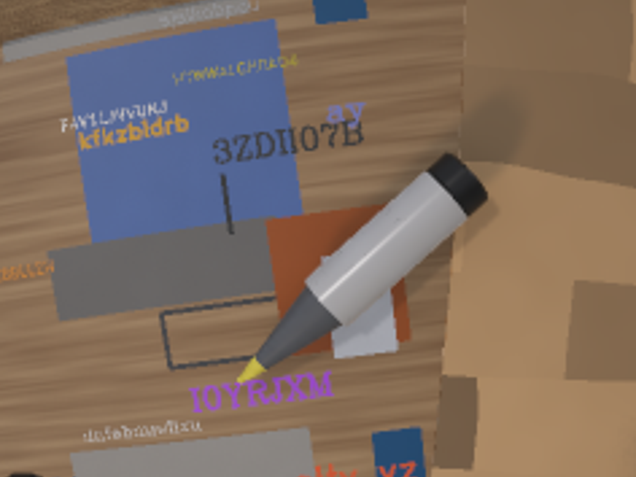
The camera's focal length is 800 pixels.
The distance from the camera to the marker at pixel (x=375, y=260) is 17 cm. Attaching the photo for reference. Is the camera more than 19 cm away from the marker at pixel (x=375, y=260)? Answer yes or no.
no
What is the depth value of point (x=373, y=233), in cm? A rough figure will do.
roughly 17 cm
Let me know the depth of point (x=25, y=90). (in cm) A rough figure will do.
roughly 18 cm
